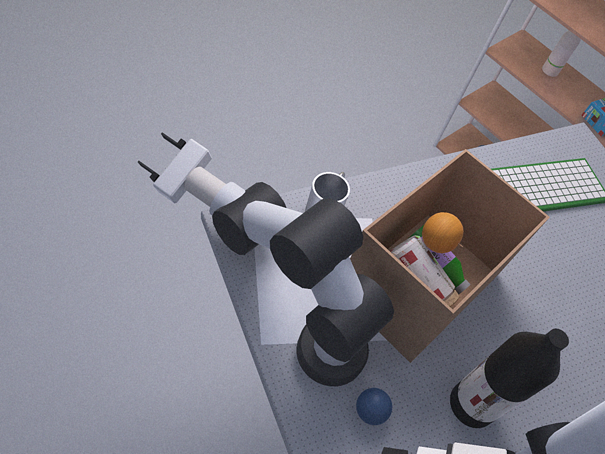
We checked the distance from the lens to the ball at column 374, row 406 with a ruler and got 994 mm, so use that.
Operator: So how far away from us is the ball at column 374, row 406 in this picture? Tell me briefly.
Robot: According to the information above, 994 mm.
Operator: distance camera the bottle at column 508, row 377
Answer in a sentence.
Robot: The camera is 897 mm from the bottle at column 508, row 377.
